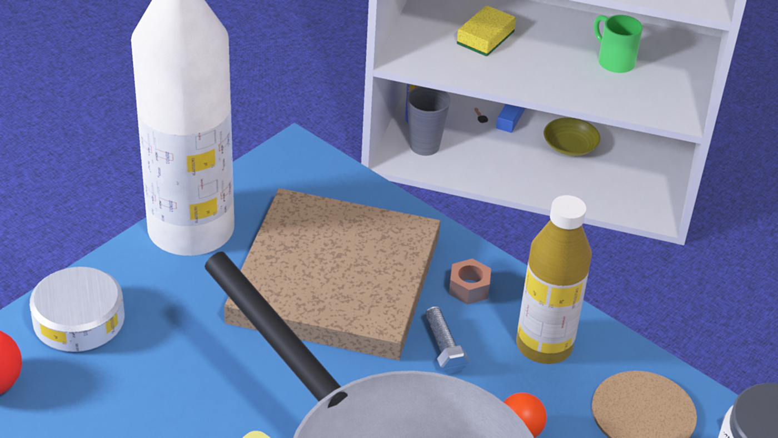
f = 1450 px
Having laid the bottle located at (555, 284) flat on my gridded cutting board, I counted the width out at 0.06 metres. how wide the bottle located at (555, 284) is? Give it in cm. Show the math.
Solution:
Actual span ~ 6.0 cm, as given
Answer: 6.0 cm
